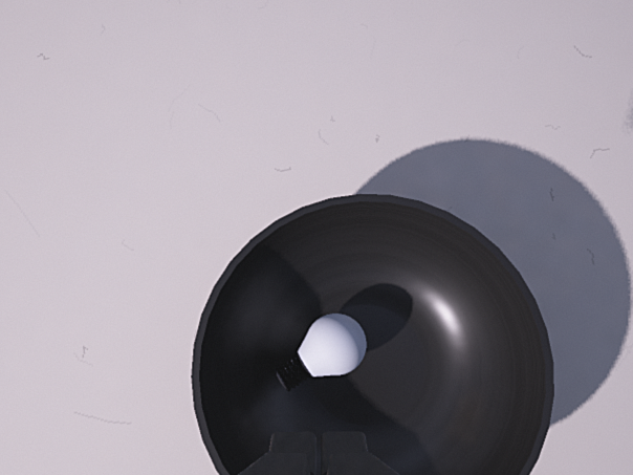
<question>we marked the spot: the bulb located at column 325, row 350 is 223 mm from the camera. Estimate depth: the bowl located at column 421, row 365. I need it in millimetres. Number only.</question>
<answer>246</answer>
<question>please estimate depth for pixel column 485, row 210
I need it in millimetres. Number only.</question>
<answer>261</answer>
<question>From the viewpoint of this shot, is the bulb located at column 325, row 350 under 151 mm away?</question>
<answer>No.</answer>
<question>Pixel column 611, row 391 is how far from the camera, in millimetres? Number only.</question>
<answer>245</answer>
